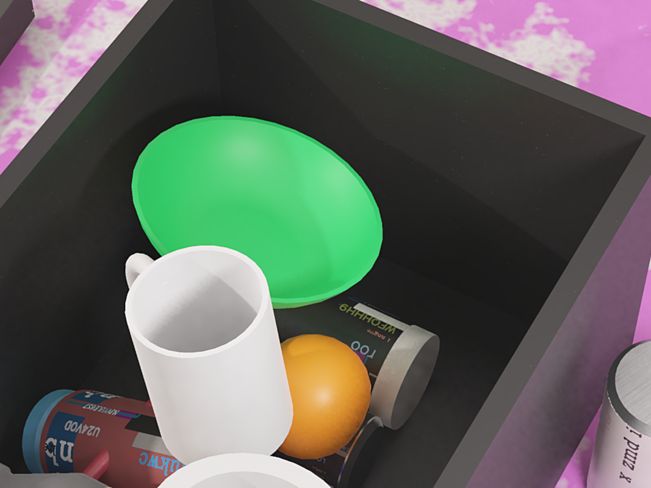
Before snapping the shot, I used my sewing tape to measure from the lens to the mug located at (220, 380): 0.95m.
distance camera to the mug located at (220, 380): 0.95m
